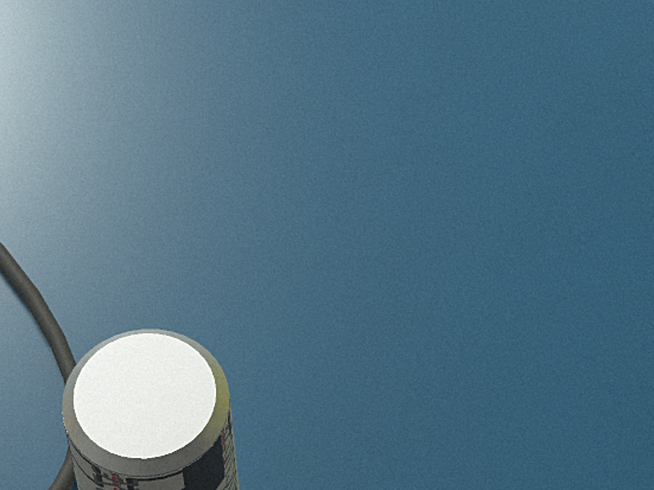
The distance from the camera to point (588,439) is 95 cm.
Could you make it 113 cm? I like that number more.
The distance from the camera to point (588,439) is 95 cm.
